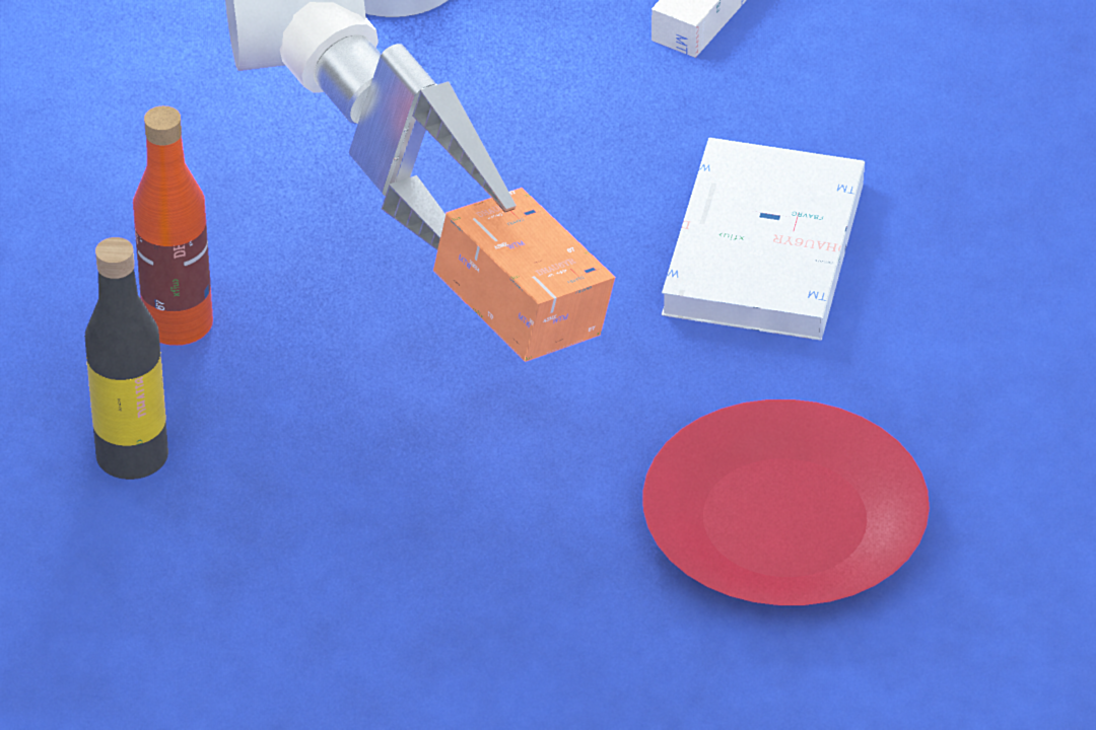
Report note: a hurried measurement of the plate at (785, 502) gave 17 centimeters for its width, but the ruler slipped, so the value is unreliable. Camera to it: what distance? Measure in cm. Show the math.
Physical size ≈ 23.2 cm
Endpoints: (643, 502), (928, 502)
Size in the image = 928 - 643 = 285 px
Focal length ≈ 4760 px
Distance = focal length × physical size / size in the image = 4760 × 23.2 / 285 = 387.5 cm
